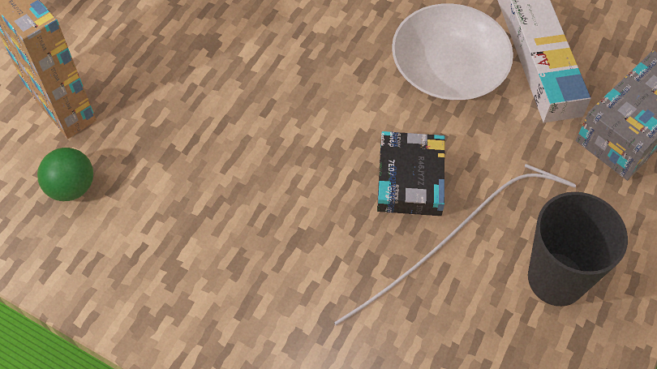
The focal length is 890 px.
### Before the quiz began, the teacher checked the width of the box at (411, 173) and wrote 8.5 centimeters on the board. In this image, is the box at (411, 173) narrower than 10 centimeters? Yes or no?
yes

